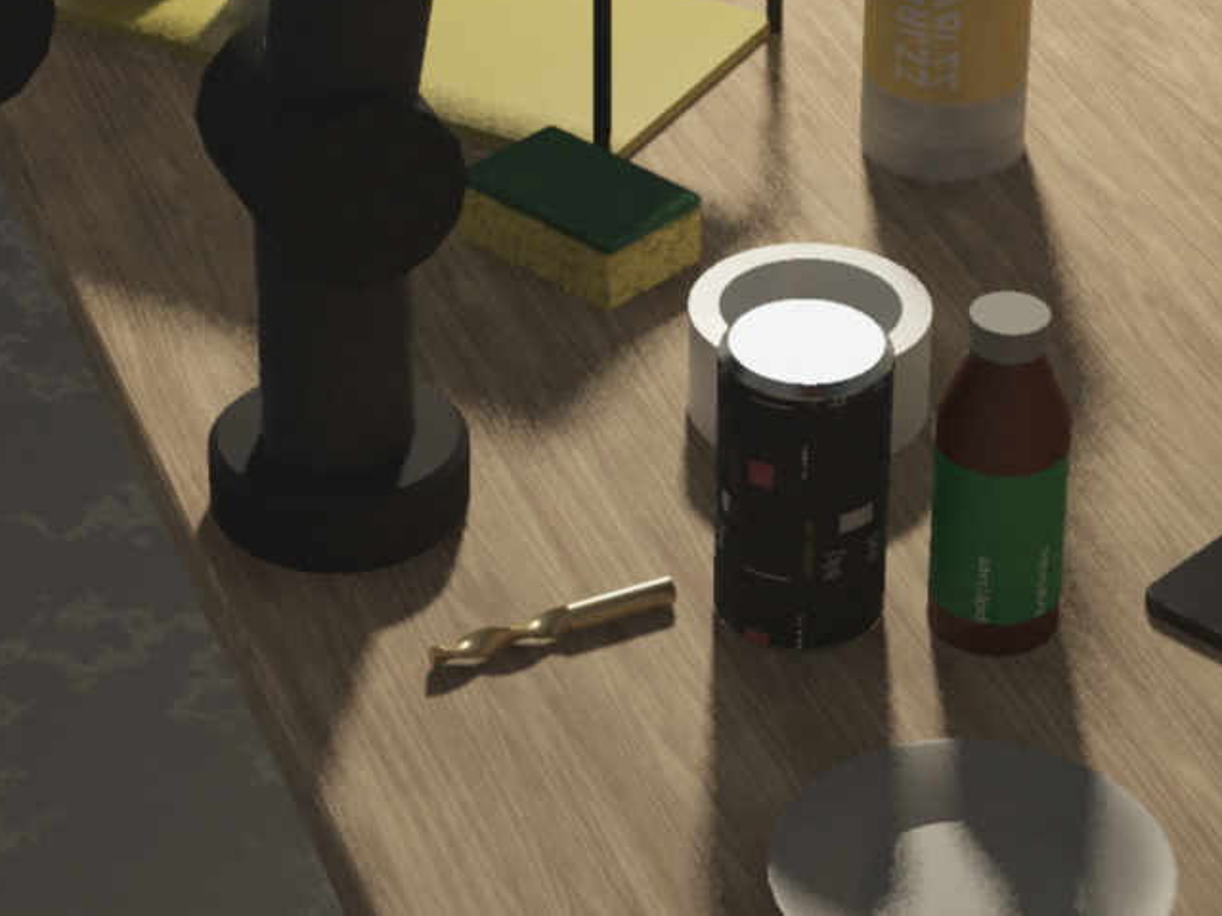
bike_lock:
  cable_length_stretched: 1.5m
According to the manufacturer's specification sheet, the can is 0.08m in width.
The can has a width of 0.08m.
